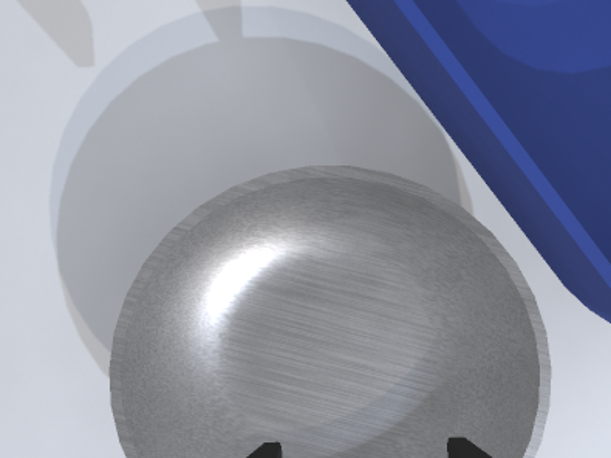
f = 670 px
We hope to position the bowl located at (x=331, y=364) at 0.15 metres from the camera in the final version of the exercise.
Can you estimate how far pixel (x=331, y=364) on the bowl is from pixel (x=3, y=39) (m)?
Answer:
Around 0.132 metres.
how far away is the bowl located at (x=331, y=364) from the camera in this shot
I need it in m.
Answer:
Roughly 0.197 metres.
